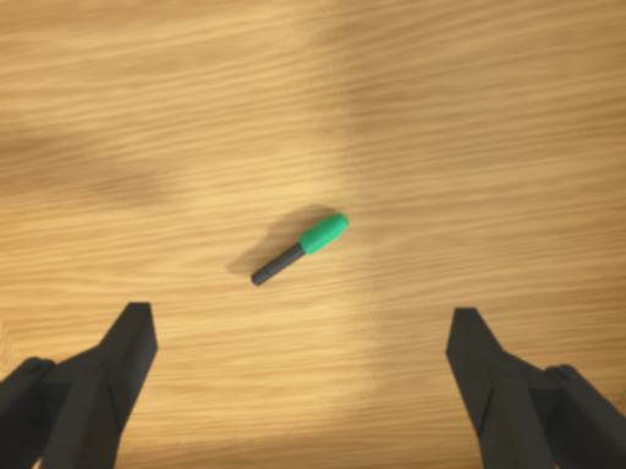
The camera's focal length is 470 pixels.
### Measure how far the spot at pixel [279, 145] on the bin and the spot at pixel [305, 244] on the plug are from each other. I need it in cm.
4.2

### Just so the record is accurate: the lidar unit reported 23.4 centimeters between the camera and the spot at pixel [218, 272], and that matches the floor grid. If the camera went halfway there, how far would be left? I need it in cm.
11.7

